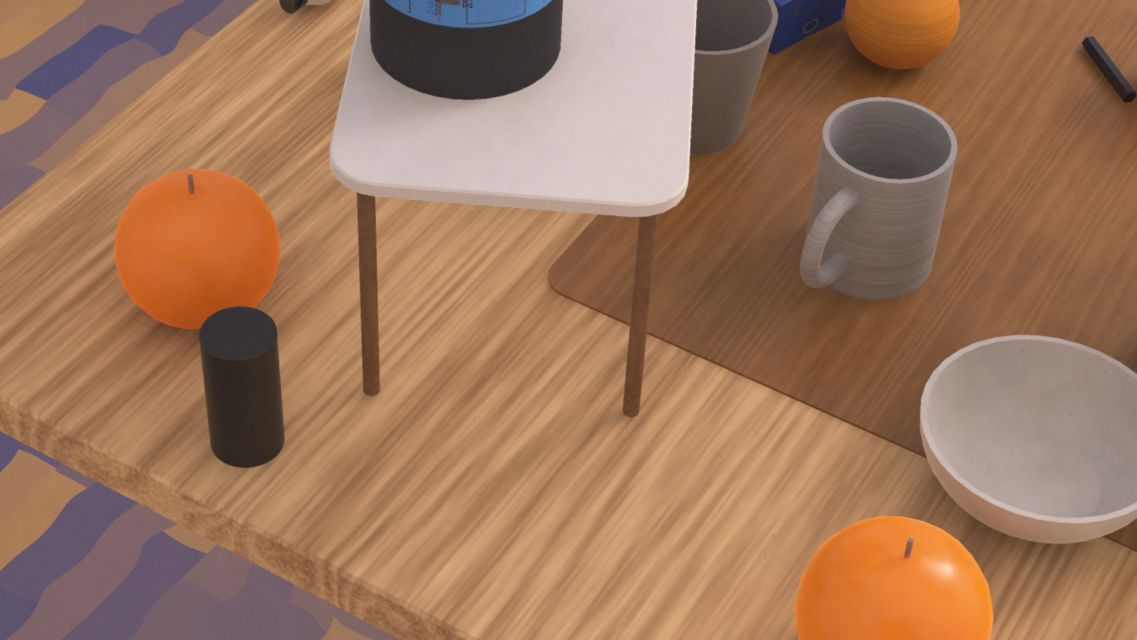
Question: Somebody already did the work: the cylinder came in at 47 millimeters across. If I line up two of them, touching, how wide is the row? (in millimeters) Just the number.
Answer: 94

